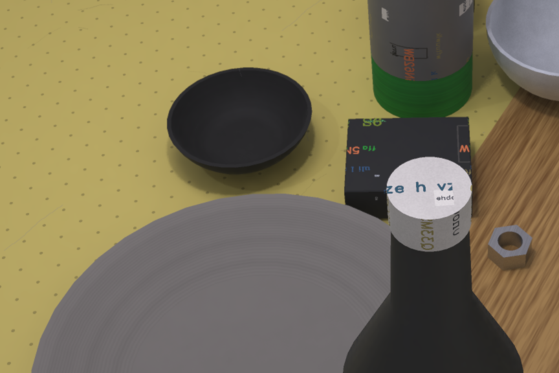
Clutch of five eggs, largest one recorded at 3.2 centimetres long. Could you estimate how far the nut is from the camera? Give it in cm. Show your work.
Real size ≈ 2.8 cm
Opposite edges: (488, 247), (531, 247)
Size in pixels = 531 - 488 = 43 px
Focal length ≈ 1180 px
Distance = focal length × real size / size in pixels = 1180 × 2.8 / 43 = 76.8 cm
